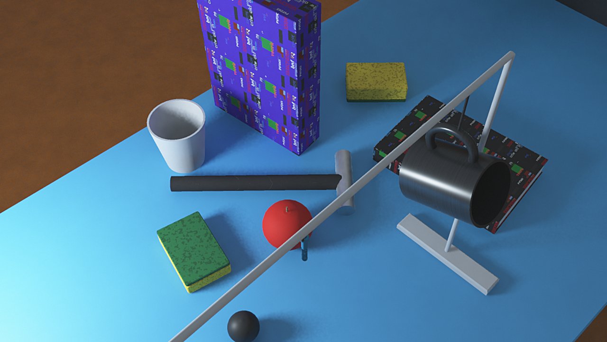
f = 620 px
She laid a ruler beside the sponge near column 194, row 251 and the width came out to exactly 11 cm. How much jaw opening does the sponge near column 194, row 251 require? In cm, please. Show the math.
Actual size = 11.0 cm (given)
There's nothing to calculate: the width is 11.0 cm.
